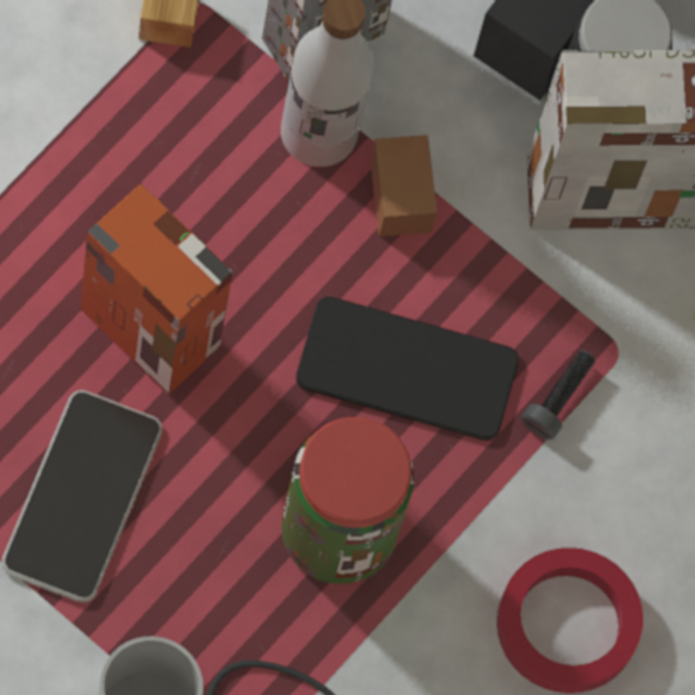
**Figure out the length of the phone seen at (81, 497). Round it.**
My estimate is 16 cm.

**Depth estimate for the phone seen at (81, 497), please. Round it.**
Maybe 341 cm.

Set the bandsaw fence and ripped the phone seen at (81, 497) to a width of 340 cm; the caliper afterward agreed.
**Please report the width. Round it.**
Roughly 7 cm. The 340 cm figure must have the wrong number or unit.

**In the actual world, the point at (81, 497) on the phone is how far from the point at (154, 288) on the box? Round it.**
My estimate is 20 cm.

